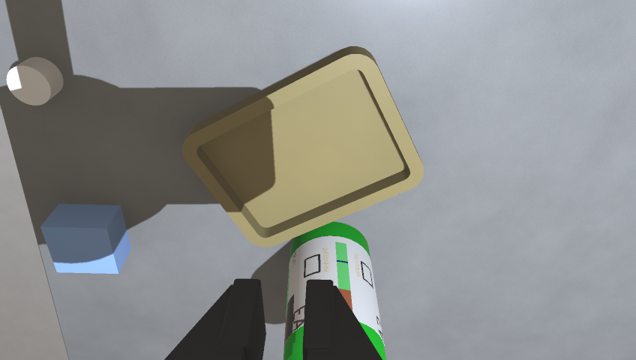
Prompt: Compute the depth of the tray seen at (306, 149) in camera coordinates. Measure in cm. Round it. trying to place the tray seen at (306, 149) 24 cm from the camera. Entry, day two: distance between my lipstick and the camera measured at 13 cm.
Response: 27 cm

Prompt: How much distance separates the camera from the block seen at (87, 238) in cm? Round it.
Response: 28 cm

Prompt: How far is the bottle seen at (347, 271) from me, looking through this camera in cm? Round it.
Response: 26 cm

